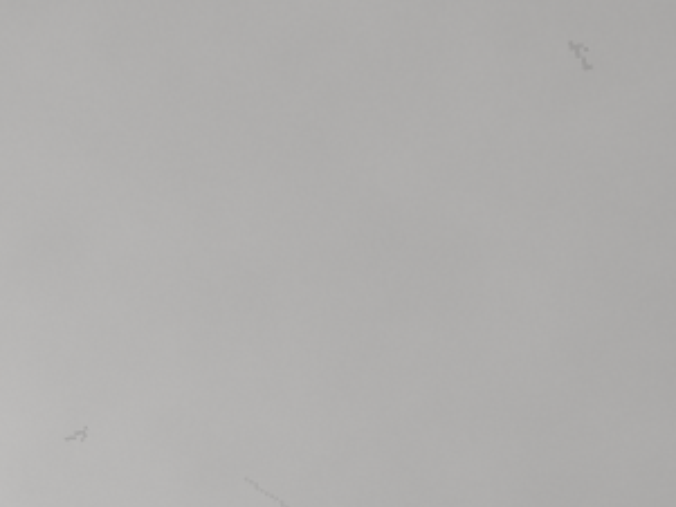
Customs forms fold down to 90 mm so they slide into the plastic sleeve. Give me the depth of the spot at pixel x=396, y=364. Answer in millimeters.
232 mm
